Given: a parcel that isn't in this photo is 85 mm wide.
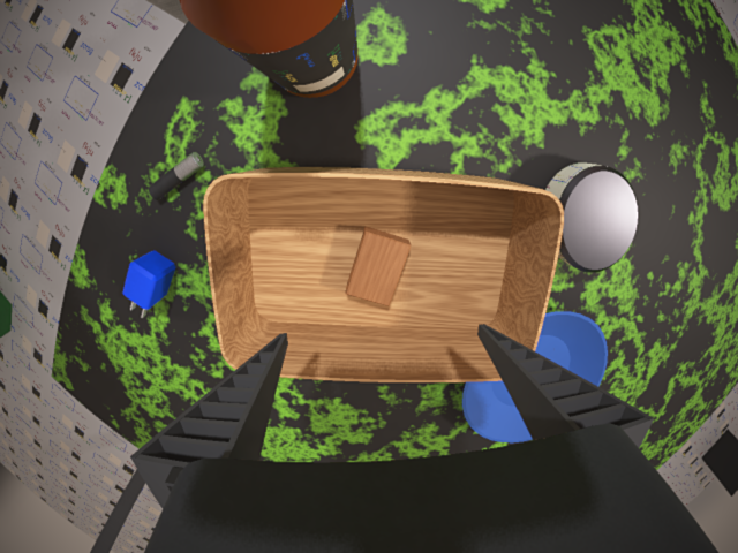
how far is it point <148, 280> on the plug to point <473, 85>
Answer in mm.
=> 286 mm
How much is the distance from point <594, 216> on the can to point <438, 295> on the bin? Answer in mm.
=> 139 mm
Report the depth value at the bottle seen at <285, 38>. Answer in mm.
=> 101 mm
